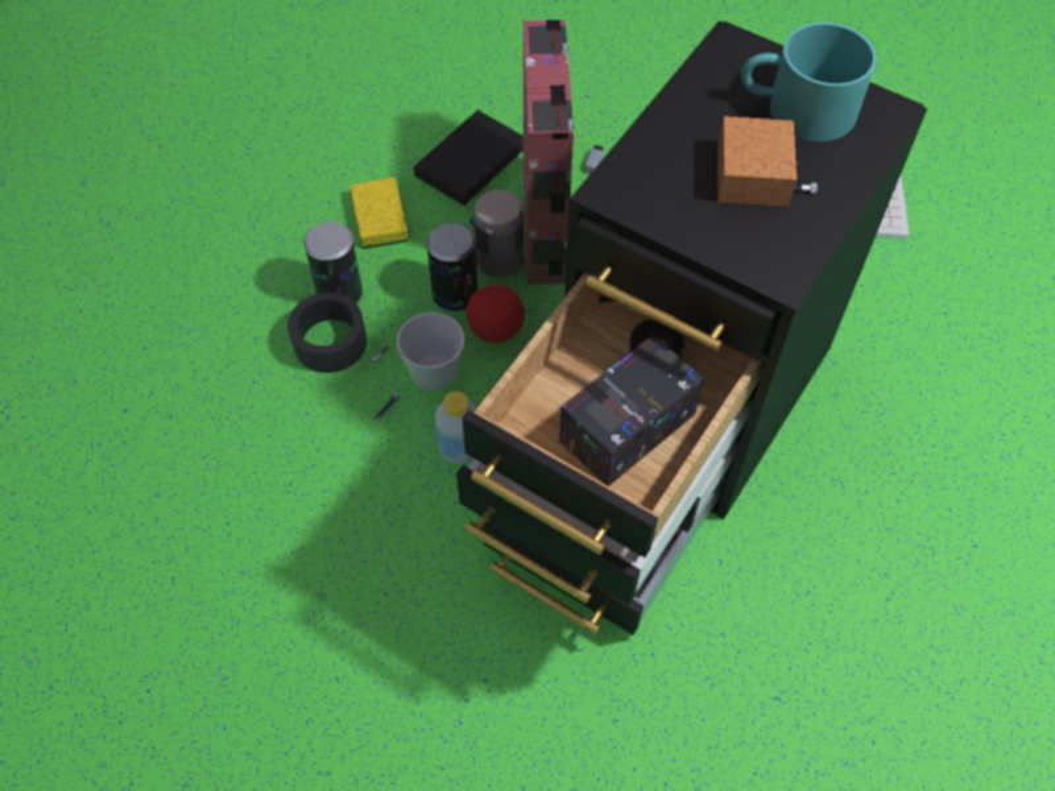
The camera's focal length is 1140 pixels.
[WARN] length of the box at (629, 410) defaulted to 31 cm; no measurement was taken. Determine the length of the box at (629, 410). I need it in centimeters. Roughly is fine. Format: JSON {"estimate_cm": 15}
